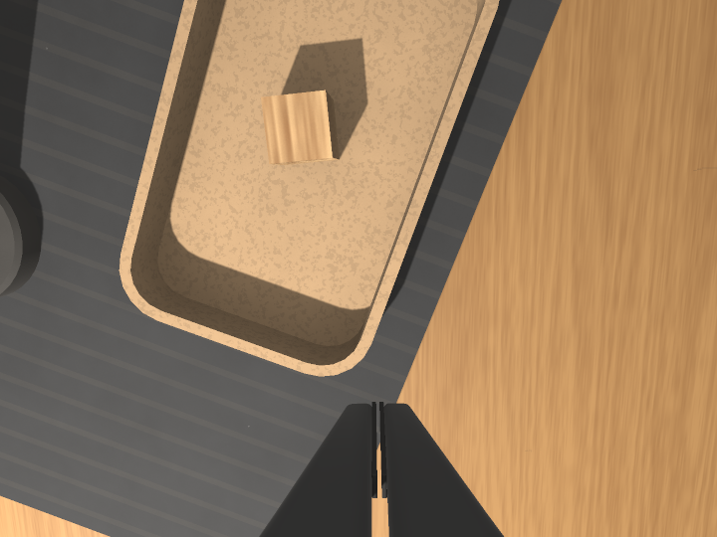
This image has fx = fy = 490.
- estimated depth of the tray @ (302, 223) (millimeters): 313
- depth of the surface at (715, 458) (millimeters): 328
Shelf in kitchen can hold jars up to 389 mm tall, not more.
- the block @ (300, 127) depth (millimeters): 267
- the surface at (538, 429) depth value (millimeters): 333
